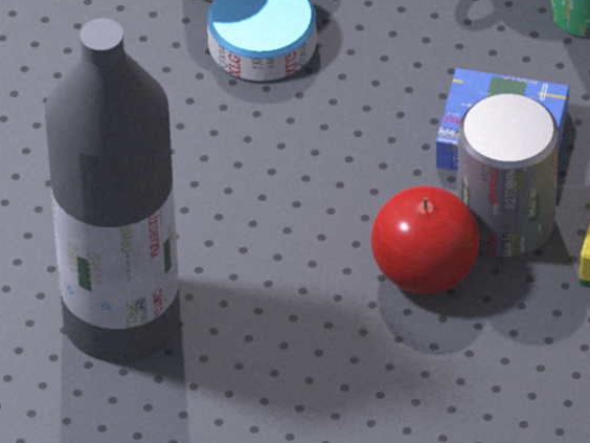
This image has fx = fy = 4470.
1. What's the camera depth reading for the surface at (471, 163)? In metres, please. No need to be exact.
Around 3.3m
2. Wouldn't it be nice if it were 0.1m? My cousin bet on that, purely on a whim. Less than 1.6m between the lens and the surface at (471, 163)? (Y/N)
N
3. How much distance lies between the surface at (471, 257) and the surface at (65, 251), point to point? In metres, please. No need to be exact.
Around 0.3m
